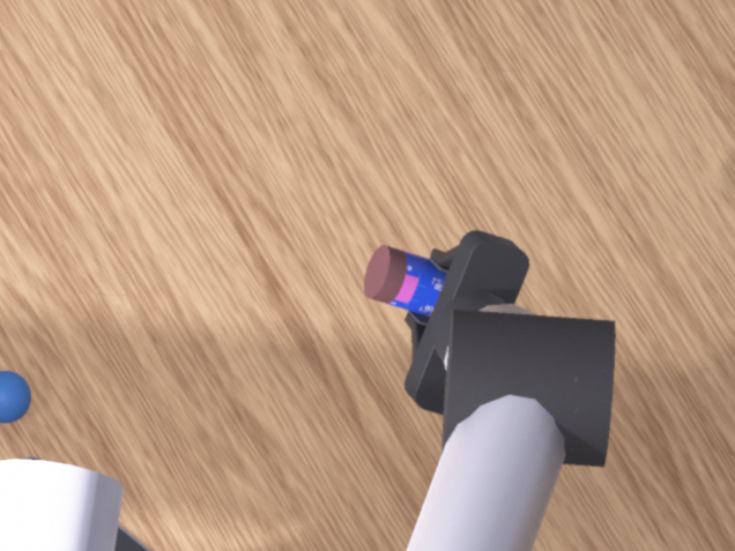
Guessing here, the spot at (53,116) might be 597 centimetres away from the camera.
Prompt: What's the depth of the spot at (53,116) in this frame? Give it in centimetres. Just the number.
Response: 564

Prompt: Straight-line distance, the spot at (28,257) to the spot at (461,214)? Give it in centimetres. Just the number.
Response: 35

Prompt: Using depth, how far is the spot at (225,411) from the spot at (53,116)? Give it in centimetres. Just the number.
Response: 28

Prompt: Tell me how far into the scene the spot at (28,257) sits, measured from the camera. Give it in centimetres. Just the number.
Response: 561

